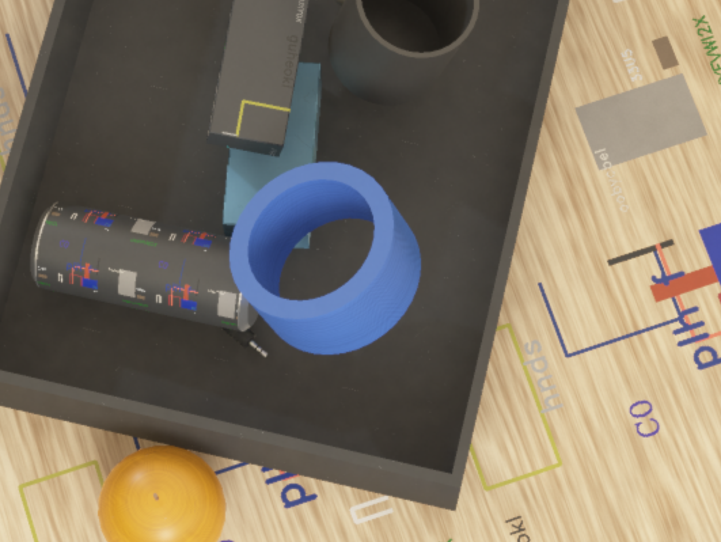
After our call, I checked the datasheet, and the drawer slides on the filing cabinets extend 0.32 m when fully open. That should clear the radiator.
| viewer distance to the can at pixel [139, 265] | 1.28 m |
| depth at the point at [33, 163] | 1.32 m |
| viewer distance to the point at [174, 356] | 1.32 m |
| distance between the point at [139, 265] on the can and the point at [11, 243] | 0.09 m |
